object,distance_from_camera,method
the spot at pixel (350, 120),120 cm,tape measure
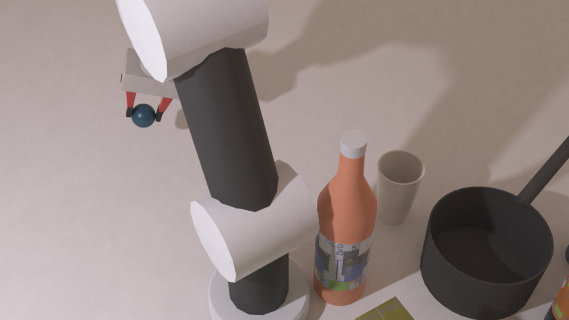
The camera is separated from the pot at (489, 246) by 100.2 cm.
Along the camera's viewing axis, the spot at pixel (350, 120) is 120 cm out.
